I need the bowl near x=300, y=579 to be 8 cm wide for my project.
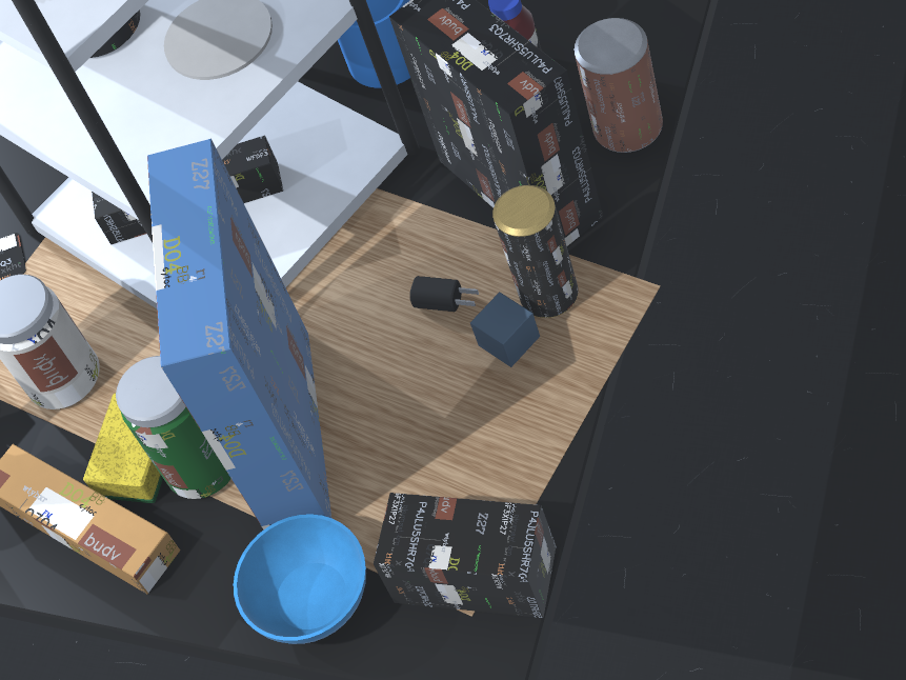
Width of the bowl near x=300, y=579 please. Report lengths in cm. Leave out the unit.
11
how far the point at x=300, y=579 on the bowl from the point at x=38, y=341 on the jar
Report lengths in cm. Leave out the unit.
31
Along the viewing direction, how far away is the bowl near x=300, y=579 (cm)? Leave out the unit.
154
